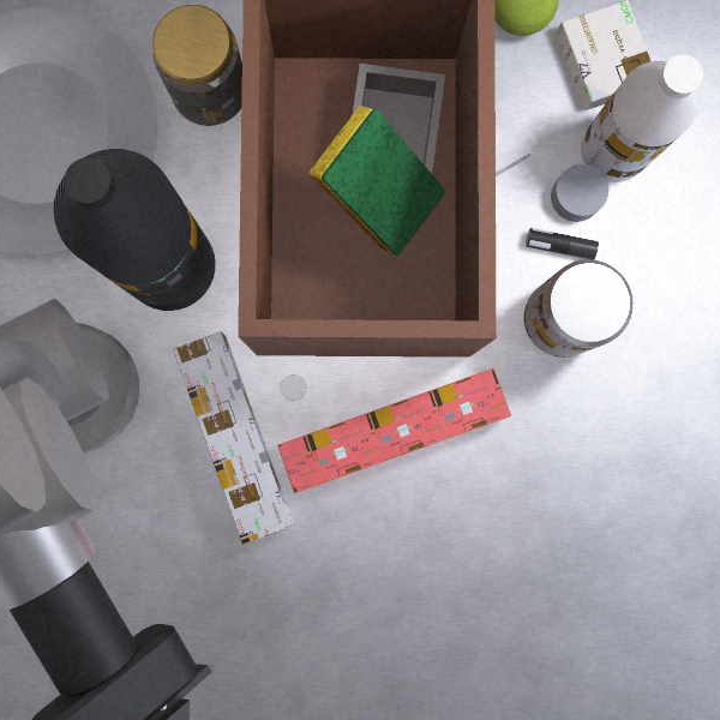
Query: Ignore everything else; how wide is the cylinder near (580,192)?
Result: 5.3 cm.
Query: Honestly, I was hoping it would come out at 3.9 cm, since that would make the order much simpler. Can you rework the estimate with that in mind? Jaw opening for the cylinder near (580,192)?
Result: 5.3 cm.
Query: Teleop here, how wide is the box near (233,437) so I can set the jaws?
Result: 4.8 cm.
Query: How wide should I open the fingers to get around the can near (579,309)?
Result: 7.1 cm.
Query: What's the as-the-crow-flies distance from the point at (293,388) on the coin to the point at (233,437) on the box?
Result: 7.8 cm.
